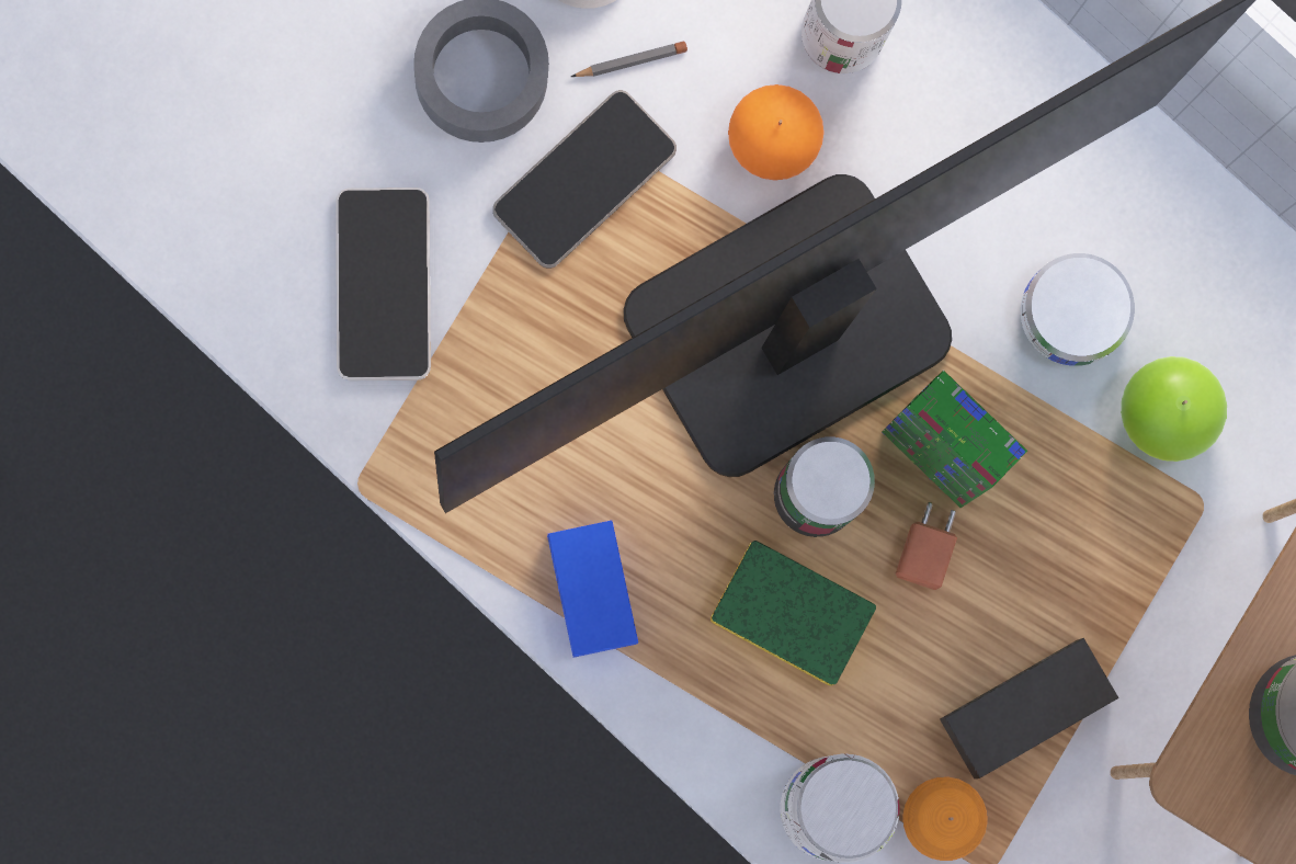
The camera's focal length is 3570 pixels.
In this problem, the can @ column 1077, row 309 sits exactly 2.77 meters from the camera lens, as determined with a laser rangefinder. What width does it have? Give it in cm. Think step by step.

Distance from the camera ≈ 277.0 cm (given)
Opposite edges: (1037, 350), (1118, 269)
Size in pixels = √((1118 - 1037)² + (350 - 269)²) = 115 px
Physical size = distance from the camera × size in pixels / focal length = 277.0 × 115 / 3570 = 8.9 cm
